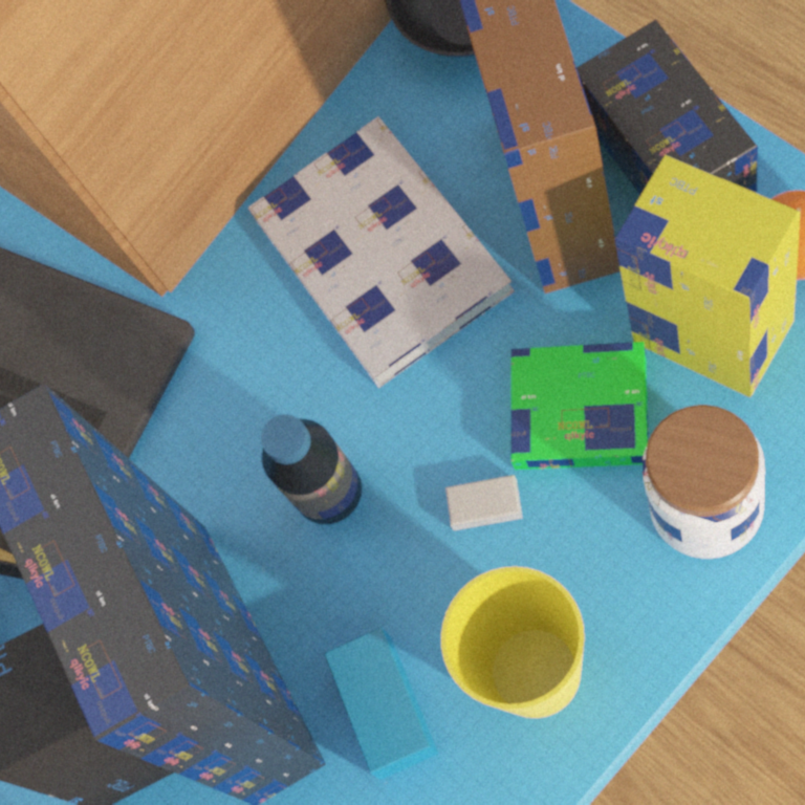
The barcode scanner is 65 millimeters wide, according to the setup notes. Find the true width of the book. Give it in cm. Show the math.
Depth ≈ 119.3 cm
Endpoints: (313, 299), (447, 201)
Size in the image = sqrt((447 - 313)^2 + (299 - 201)^2) = 166 px
Focal length ≈ 1610 px
Physical size = depth * size in the image / focal length = 119.3 * 166 / 1610 = 12.3 cm
